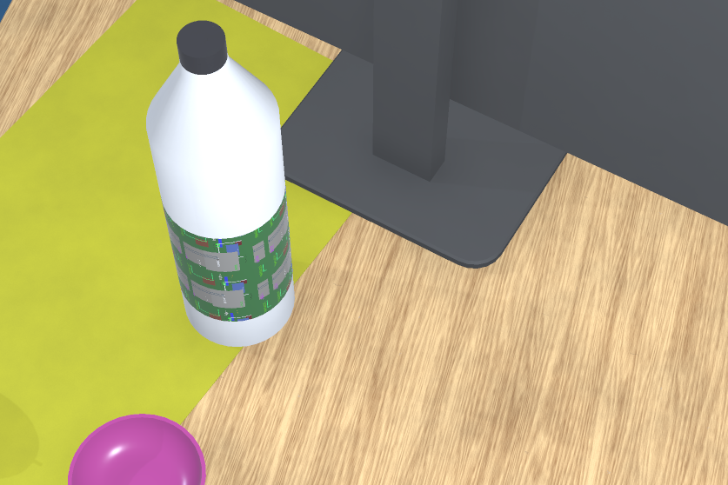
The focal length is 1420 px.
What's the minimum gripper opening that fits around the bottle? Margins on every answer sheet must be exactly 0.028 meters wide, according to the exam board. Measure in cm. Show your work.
Depth: about 96.2 cm
Edge pixels: (159, 188), (285, 178)
Size in pixels = sqrt((285 - 159)^2 + (188 - 178)^2) = 126 px
Physical size = depth * size in pixels / focal length = 96.2 * 126 / 1420 = 8.5 cm
